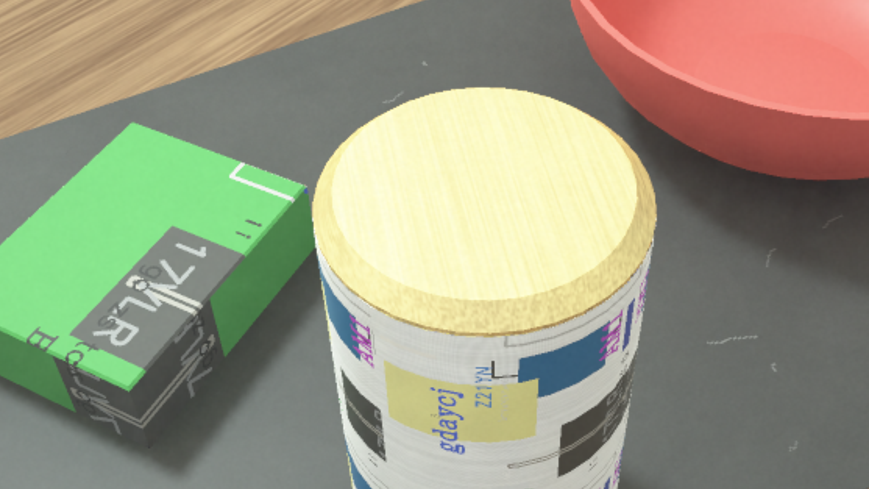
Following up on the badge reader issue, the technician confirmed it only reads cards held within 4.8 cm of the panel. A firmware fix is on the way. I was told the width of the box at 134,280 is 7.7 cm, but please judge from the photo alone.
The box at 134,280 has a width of 9 cm.
